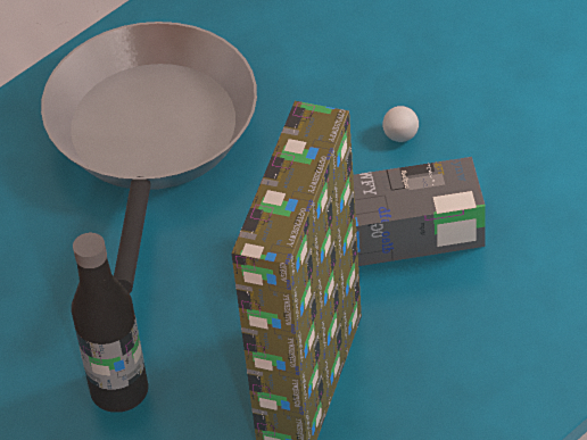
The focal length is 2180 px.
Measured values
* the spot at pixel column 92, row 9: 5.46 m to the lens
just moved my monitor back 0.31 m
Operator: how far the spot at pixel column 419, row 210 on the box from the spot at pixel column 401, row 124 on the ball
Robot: I get 0.22 m.
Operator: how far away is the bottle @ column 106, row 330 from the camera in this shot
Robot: Depth: 2.93 m.
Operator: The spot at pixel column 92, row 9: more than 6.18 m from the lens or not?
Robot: Nope
